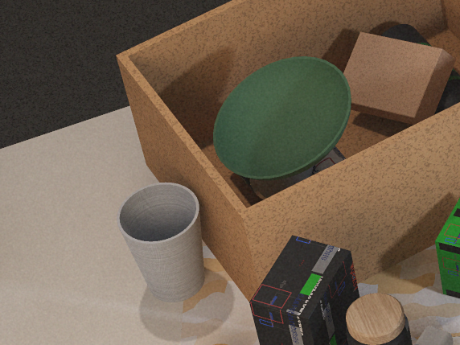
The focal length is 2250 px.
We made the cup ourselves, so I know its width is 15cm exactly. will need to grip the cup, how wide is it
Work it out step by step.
Physical size: about 15.0 cm (your figure)
There's nothing to calculate: the width is 15.0 cm.
